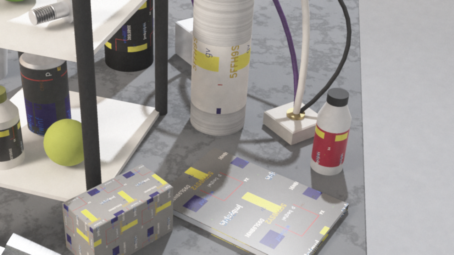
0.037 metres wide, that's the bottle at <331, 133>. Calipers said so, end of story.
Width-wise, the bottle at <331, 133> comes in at 0.037 metres.
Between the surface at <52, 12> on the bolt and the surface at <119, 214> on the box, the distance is 0.205 metres.
